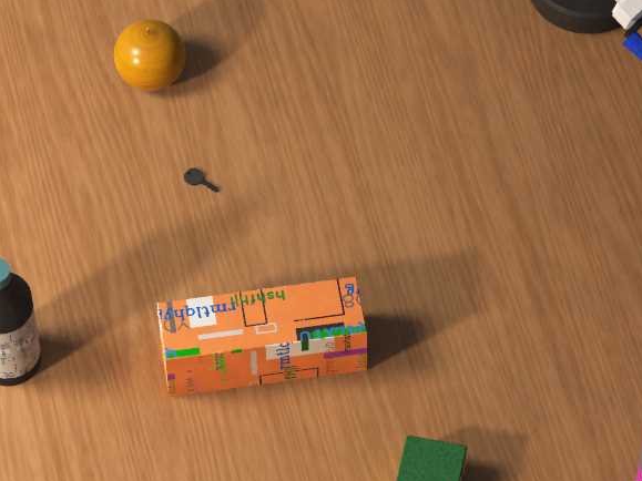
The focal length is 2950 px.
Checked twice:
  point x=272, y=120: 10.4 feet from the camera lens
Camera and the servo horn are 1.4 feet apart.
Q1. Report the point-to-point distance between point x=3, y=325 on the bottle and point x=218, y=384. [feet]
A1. About 0.8 feet.

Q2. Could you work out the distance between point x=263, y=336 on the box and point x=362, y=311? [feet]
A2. About 0.3 feet.

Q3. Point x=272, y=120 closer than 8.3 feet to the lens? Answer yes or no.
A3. No.

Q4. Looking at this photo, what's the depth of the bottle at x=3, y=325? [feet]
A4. About 9.5 feet.

